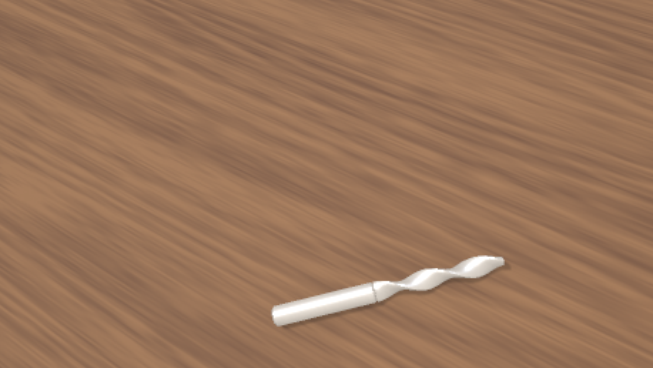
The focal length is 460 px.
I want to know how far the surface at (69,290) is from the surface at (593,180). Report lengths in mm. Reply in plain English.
approx 135 mm

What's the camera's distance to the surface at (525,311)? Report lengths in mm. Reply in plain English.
Somewhere near 99 mm.

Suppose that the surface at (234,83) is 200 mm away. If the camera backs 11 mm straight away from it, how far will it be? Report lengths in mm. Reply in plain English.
That would be 211 mm.

